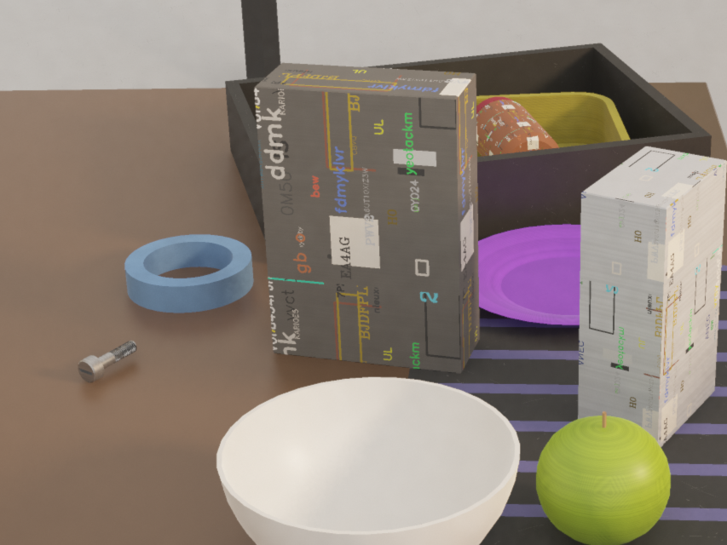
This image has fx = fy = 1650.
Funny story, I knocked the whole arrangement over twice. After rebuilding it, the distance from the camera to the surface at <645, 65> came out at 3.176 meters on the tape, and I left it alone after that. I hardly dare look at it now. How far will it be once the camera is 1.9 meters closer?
1.276 meters.

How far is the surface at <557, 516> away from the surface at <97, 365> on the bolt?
Roughly 0.313 meters.

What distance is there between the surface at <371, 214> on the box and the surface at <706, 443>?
Roughly 0.223 meters.

